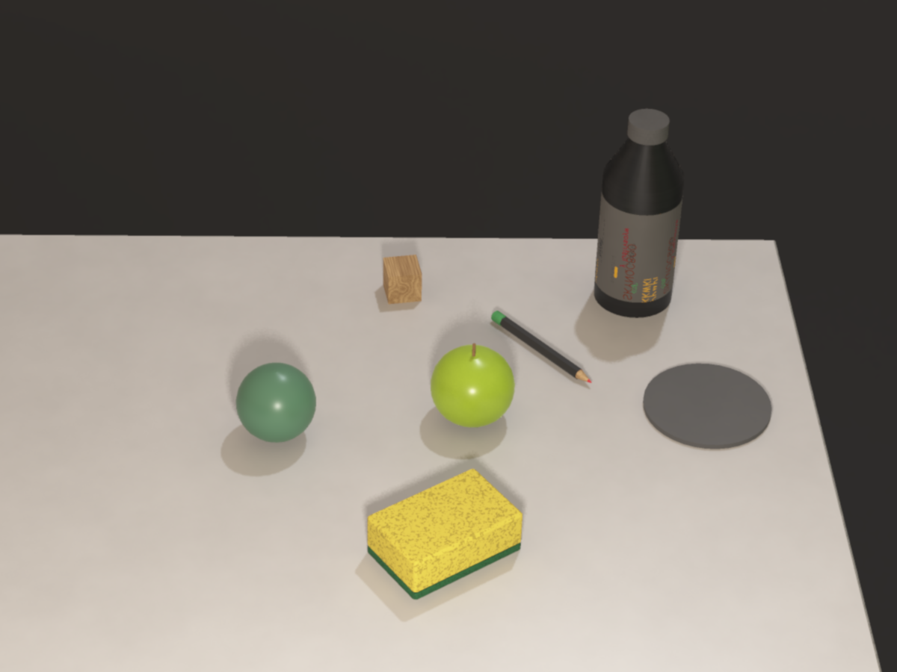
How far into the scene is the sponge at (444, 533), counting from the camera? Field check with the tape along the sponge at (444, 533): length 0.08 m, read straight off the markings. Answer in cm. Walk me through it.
Actual span = 8.0 cm (from the question)
Opposite edges: (379, 564), (509, 501)
Apparent span = sqrt((509 - 379)^2 + (564 - 501)^2) = 144 px
Focal length ≈ 2110 px
Distance = focal length * actual span / apparent span = 2110 * 8.0 / 144 = 117.2 cm
